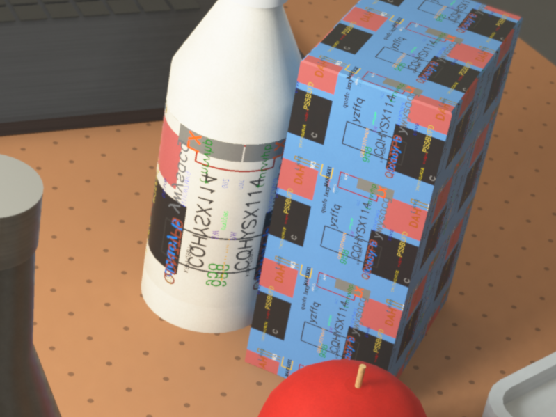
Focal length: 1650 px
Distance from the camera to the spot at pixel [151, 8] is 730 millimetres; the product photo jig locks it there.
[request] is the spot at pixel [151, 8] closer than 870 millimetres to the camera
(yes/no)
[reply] Yes.
